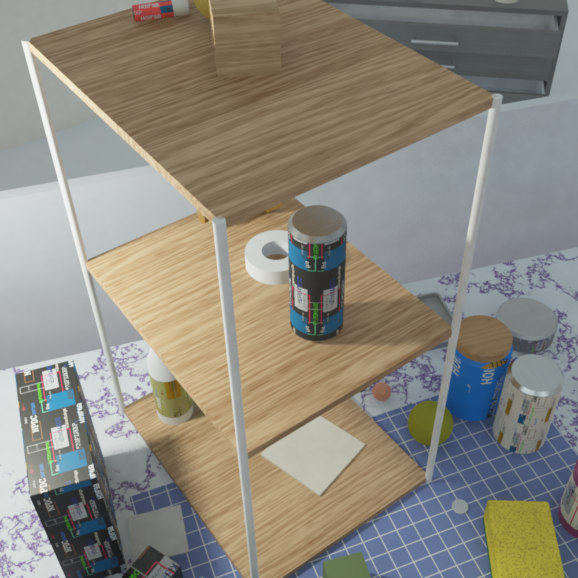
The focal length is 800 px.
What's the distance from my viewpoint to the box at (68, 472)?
about 0.775 m
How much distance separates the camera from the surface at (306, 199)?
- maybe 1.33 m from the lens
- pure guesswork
about 1.244 m
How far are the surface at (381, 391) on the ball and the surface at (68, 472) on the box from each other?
about 0.438 m
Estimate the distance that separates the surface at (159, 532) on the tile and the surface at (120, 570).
about 0.061 m
